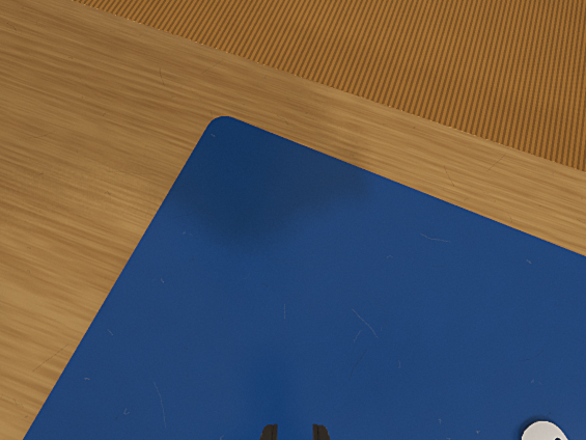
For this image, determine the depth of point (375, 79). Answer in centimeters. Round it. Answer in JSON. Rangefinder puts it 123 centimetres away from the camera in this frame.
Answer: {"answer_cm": 123}
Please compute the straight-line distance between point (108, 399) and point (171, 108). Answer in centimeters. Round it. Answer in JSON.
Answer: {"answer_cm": 18}
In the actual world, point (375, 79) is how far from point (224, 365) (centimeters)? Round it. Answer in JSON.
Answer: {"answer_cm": 116}
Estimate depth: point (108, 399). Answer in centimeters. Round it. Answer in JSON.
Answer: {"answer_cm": 21}
